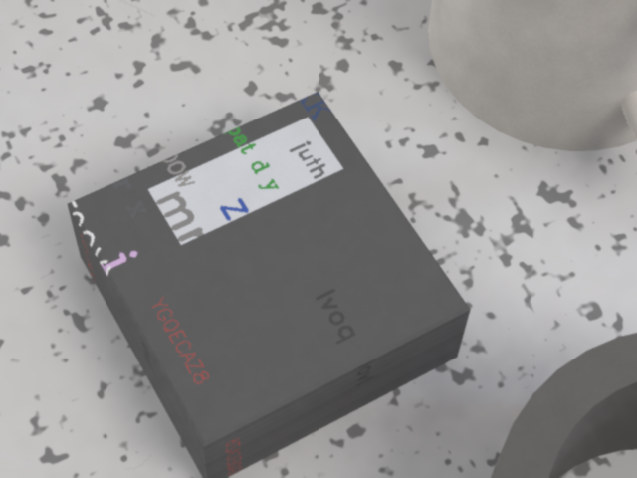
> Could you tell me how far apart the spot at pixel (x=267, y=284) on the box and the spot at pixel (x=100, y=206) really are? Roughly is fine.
5 centimetres.
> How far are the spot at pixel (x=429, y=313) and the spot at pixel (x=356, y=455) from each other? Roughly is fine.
4 centimetres.
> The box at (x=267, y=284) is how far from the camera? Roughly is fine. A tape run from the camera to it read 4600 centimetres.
That 4600 centimetres doesn't fit this picture. I'd estimate 34 centimetres.
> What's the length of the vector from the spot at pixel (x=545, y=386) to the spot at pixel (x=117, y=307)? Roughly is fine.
11 centimetres.
